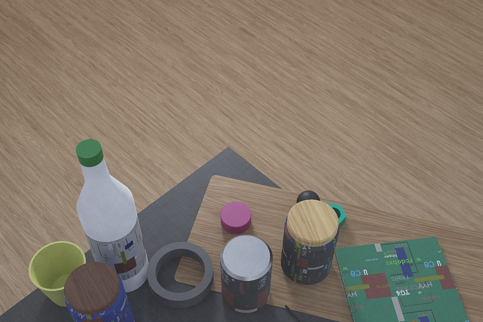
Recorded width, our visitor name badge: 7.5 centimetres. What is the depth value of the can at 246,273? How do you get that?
Real span ≈ 7.1 cm
Edge pixels: (220, 273), (271, 273)
Apparent span = 271 - 220 = 51 px
Focal length ≈ 610 px
Depth = focal length × real span / apparent span = 610 × 7.1 / 51 = 84.9 cm
